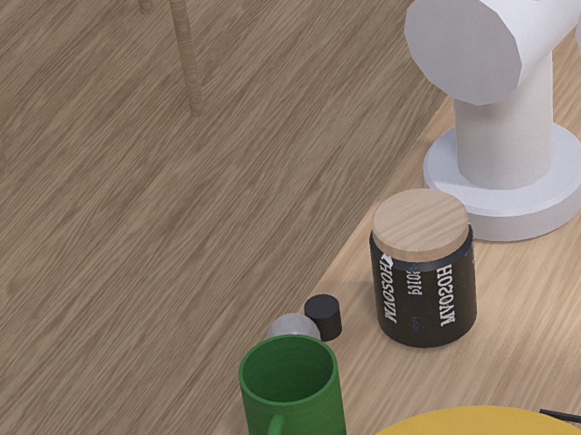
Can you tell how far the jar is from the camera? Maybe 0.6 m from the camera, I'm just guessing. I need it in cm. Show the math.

Real span ≈ 7.8 cm
Endpoints: (372, 270), (475, 265)
Apparent span = √((475 - 372)² + (270 - 265)²) = 103 px
Focal length ≈ 1700 px
Depth = focal length · real span / apparent span = 1700 · 7.8 / 103 = 128.7 cm
